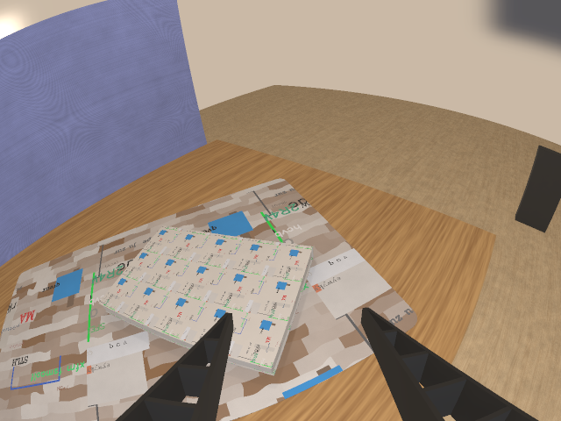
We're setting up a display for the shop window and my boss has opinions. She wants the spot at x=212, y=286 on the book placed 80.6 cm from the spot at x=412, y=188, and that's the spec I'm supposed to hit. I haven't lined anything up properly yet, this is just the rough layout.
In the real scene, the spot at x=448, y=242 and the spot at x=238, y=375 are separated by 31.7 cm, point to point.
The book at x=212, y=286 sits 31 cm from the camera.
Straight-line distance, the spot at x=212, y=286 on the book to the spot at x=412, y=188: 208.7 cm.
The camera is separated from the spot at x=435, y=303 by 27.2 cm.
